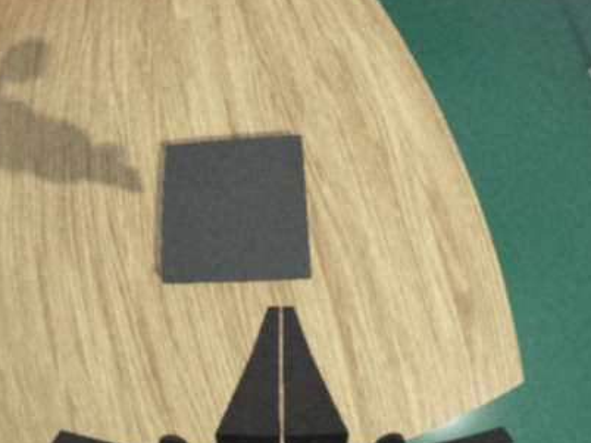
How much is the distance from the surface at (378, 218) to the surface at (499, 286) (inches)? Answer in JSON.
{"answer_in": 3.9}
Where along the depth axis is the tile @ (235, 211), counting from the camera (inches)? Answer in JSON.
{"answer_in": 8}
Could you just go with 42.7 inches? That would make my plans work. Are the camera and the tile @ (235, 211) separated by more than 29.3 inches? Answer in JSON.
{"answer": false}
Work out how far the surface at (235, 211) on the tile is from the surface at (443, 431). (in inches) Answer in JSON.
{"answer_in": 40.6}
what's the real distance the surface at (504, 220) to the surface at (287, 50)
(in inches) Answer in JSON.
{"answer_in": 40.2}
